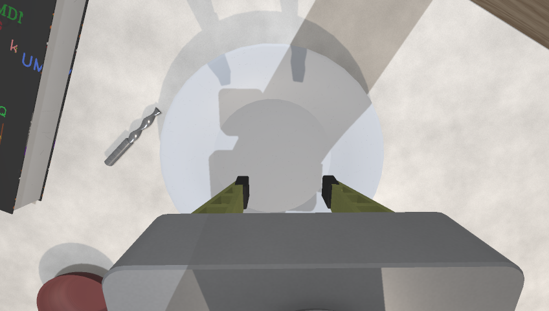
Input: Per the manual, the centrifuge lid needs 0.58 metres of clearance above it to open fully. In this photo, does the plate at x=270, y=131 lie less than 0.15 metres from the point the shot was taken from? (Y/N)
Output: N
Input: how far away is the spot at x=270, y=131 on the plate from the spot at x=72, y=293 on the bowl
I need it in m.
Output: about 0.32 metres
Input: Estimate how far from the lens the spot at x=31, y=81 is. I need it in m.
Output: about 0.2 metres
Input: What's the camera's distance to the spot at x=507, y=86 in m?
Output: about 0.23 metres
